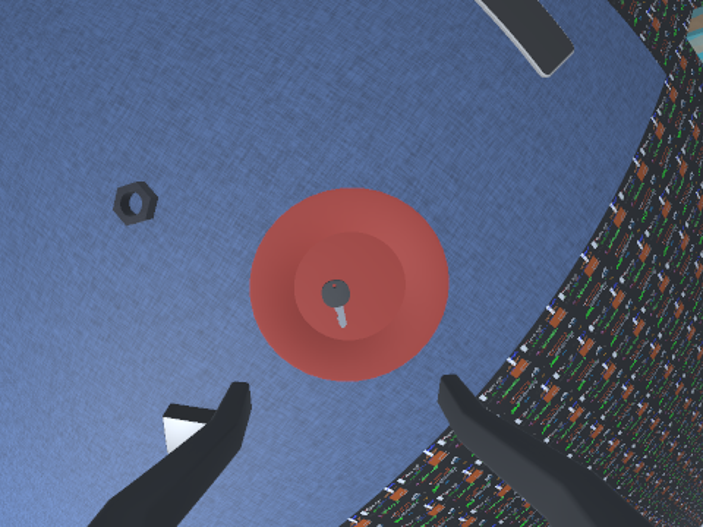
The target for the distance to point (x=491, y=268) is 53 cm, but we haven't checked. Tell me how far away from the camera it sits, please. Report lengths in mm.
381 mm.
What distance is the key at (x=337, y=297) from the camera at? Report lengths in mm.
Around 363 mm.
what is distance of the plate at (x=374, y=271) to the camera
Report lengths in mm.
365 mm.
